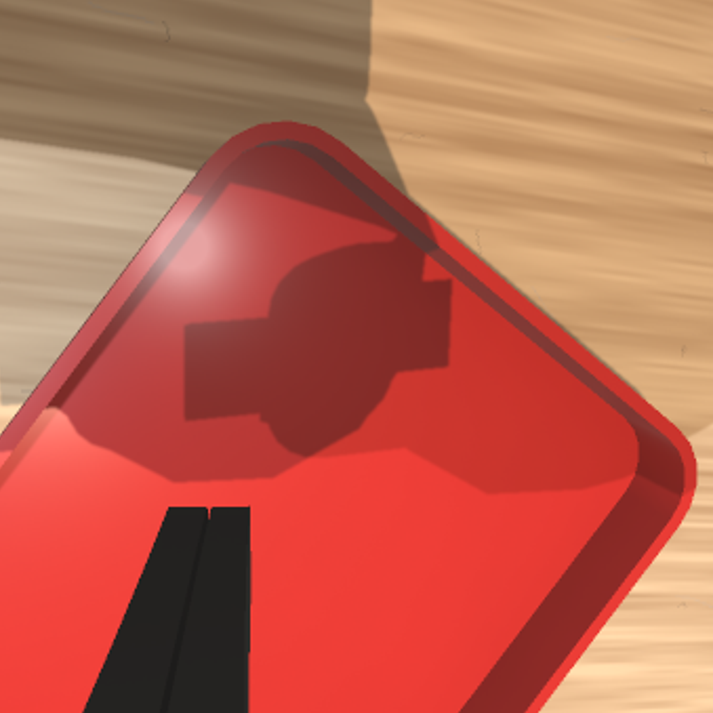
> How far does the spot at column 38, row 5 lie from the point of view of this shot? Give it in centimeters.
9.9
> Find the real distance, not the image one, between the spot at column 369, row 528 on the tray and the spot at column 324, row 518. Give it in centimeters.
1.2
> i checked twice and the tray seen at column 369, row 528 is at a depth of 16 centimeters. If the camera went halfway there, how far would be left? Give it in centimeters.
8
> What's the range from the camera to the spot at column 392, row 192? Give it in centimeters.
12.1
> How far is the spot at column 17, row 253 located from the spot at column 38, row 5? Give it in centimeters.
5.3
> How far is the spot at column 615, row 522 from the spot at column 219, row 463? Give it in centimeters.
11.4
